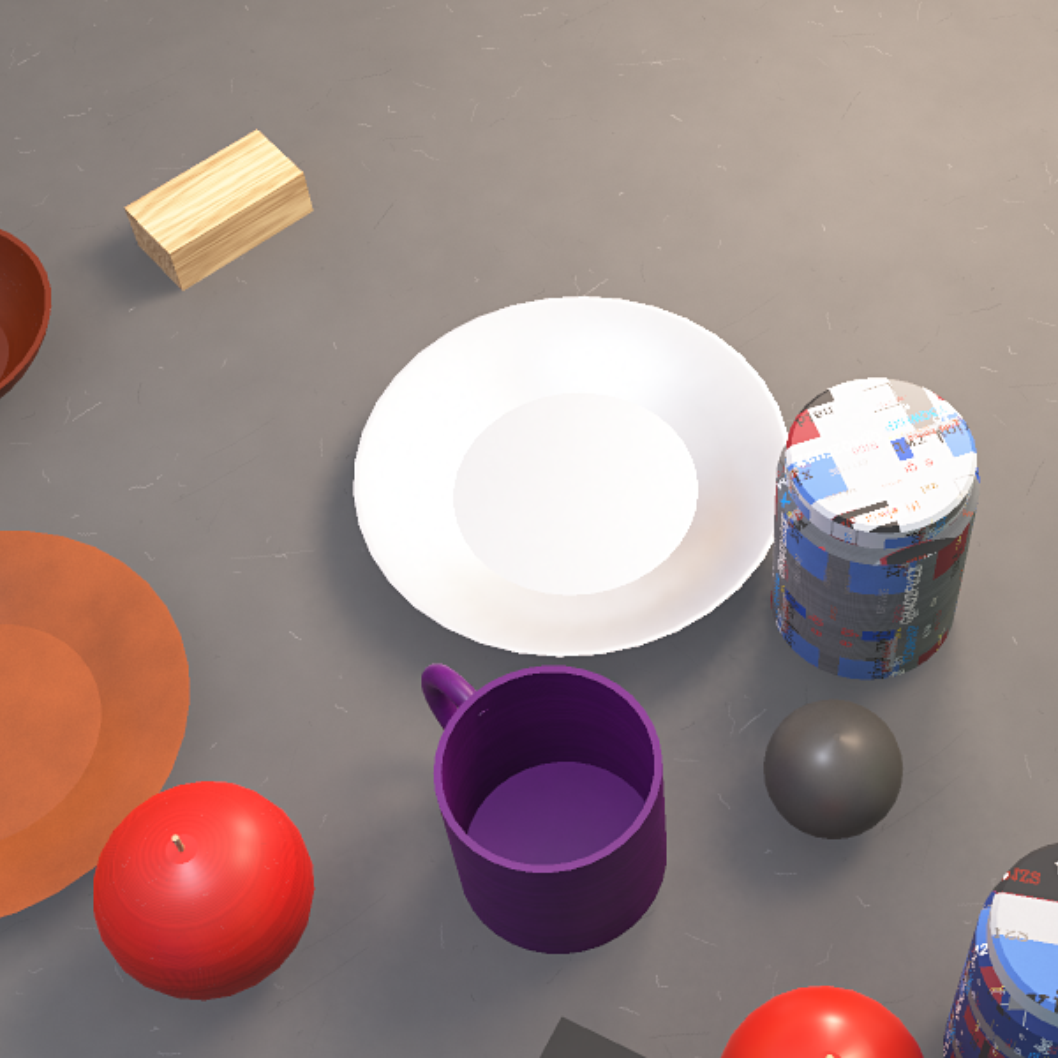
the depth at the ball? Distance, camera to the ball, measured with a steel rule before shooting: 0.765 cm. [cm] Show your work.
0.765 cm can't be right, so I'll go by the picture.
Actual size ≈ 5.5 cm
Opposite edges: (764, 769), (901, 769)
Size in pixels = 901 − 764 = 137 px
Focal length ≈ 1910 px
Distance from the camera = focal length × actual size ÷ size in pixels = 1910 × 5.5 ÷ 137 = 76.7 cm
